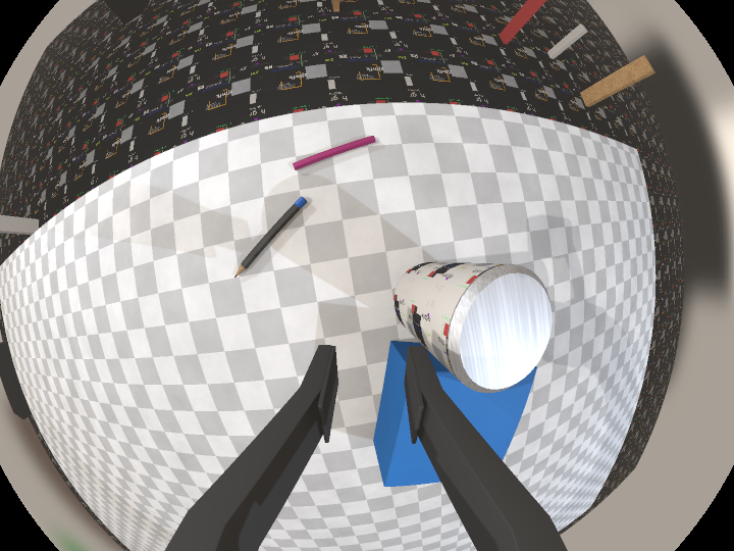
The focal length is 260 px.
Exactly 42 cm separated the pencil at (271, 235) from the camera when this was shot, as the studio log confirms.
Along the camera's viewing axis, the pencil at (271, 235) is 42 cm out.
